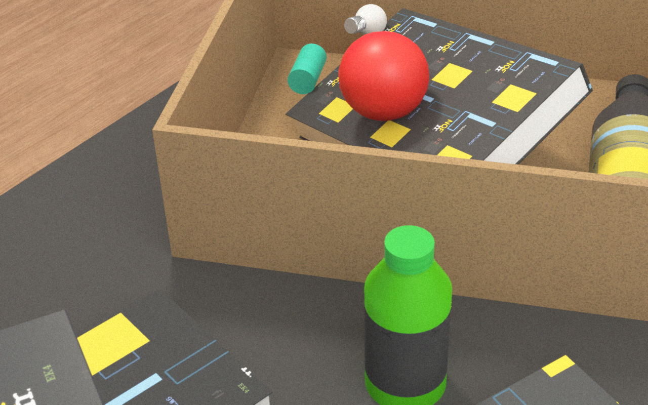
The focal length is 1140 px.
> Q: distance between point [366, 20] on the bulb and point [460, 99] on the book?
13.6 centimeters
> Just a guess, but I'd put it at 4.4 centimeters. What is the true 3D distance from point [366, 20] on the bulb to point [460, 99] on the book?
Around 13.6 centimeters, point to point.
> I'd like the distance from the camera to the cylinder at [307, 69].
About 95.1 centimeters from the camera.
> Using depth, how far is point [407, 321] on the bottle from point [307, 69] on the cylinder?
About 32.5 centimeters, straight-line.
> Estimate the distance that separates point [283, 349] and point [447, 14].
37.7 centimeters
